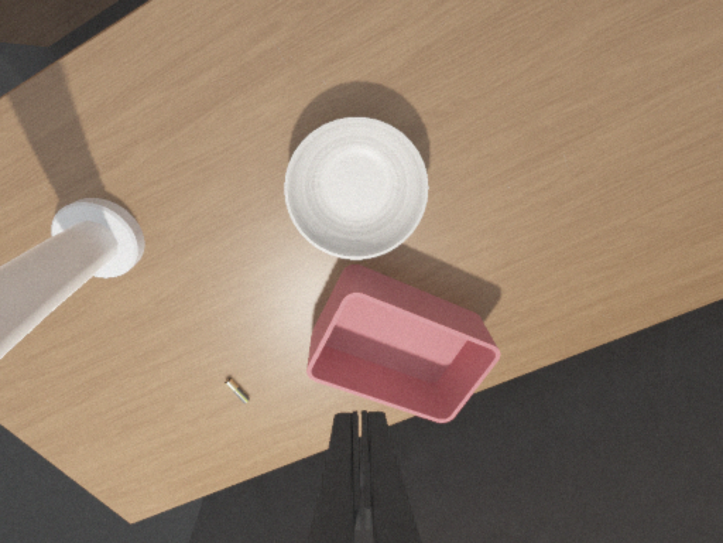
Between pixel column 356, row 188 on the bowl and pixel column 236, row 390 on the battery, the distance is 330 millimeters.
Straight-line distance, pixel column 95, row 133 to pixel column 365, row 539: 681 millimeters.
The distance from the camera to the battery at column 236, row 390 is 545 millimeters.
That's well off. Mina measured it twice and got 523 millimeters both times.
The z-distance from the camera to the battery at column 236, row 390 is 523 millimeters.
